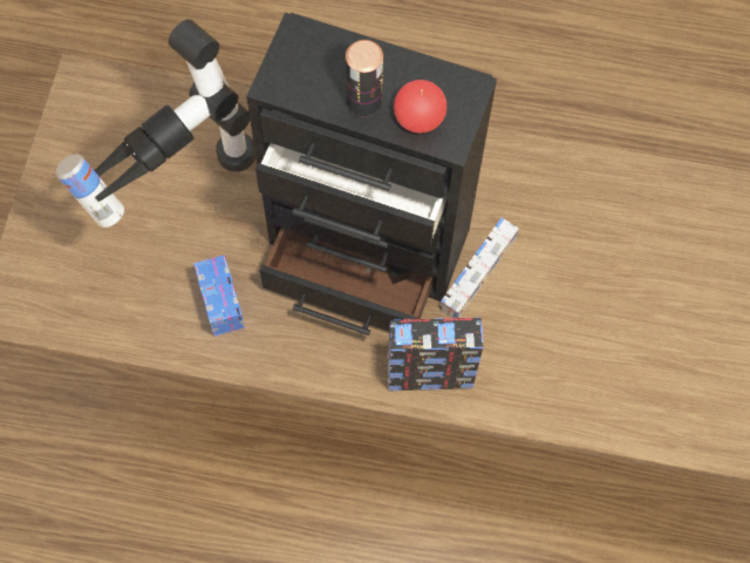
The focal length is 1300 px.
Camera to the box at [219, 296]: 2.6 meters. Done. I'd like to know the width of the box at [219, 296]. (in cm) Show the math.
Depth ≈ 260.0 cm (given)
Opposite edges: (204, 299), (235, 291)
Apparent size = √((235 - 204)² + (299 - 291)²) = 32 px
Physical size = depth × apparent size / focal length = 260.0 × 32 / 1300 = 6.4 cm
